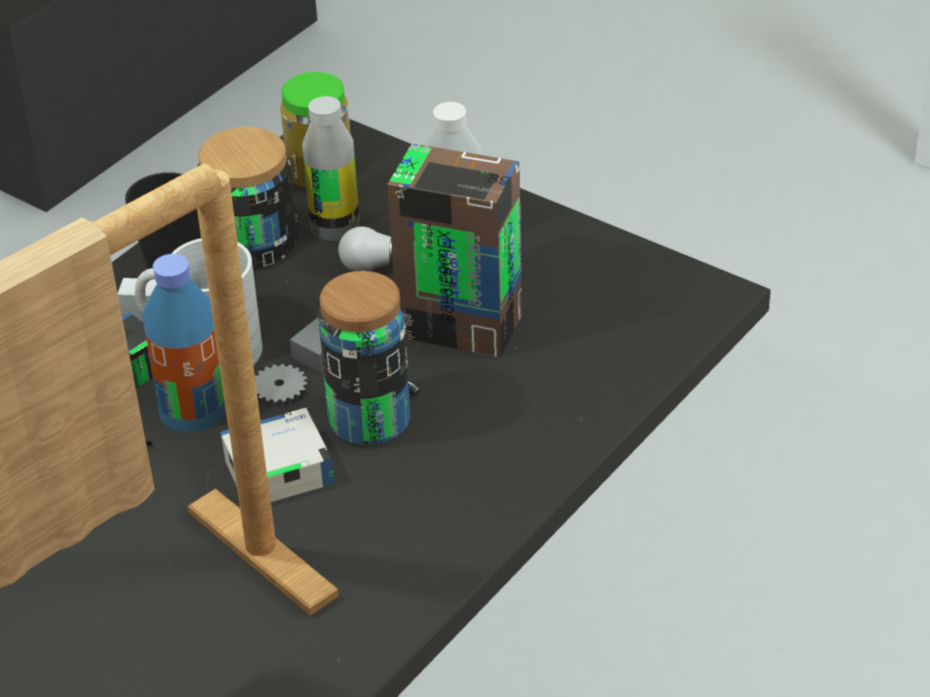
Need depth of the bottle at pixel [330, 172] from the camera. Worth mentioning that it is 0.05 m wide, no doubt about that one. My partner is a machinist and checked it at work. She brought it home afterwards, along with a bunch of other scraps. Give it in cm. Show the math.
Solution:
Actual size: about 5.0 cm (your figure)
Endpoints: (304, 170), (355, 166)
Size in the image = sqrt((355 - 304)^2 + (170 - 166)^2) = 51 px
Focal length: about 2050 px
Depth = focal length * actual size / size in the image = 2050 * 5.0 / 51 = 201.0 cm
